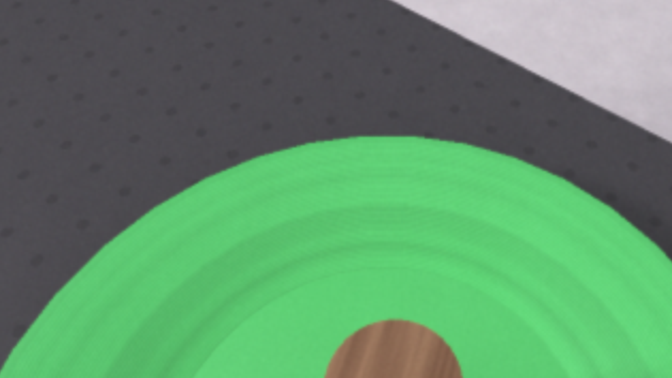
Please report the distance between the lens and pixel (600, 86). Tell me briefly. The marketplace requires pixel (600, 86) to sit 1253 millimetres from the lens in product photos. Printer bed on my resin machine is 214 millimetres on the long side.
About 1323 millimetres from the camera.
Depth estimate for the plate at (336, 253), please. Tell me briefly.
Looks like 246 millimetres.
